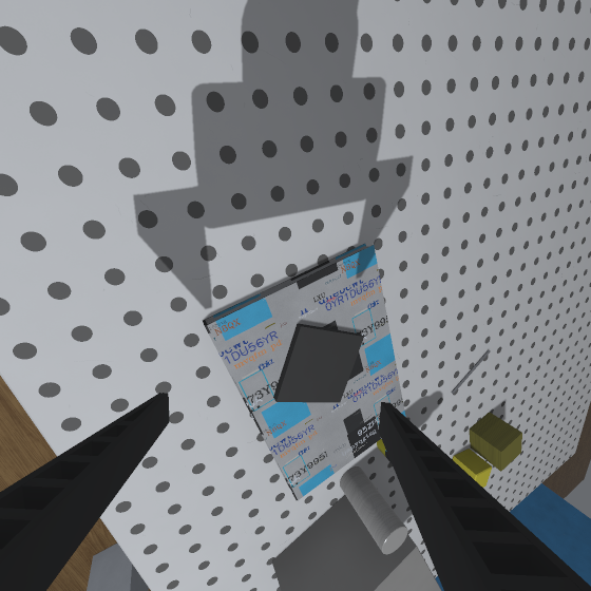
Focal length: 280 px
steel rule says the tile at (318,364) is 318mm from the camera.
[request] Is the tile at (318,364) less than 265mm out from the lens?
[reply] no
